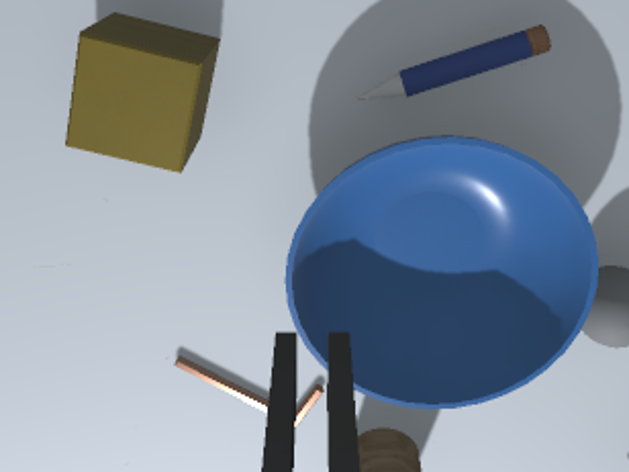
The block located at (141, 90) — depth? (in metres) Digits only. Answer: 0.278
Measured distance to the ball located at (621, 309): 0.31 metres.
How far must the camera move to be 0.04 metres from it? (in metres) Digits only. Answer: 0.27
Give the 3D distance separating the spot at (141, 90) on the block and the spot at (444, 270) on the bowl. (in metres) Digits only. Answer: 0.166
